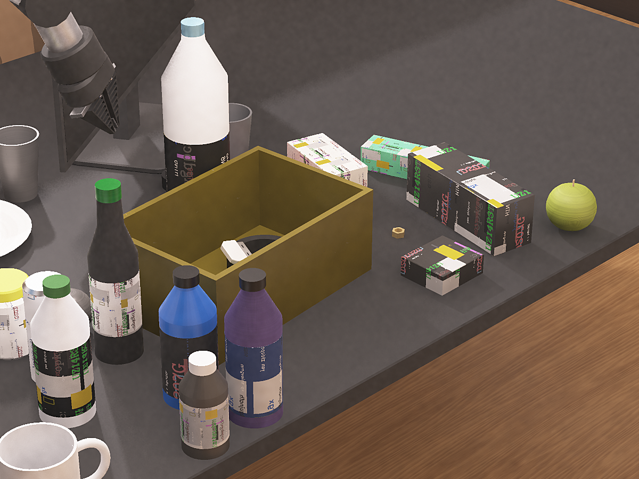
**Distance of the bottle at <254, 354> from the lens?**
Approx. 179 cm.

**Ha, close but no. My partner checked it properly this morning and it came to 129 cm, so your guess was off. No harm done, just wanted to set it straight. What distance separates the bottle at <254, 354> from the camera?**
129 cm.

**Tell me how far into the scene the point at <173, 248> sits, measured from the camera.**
Approx. 153 cm.

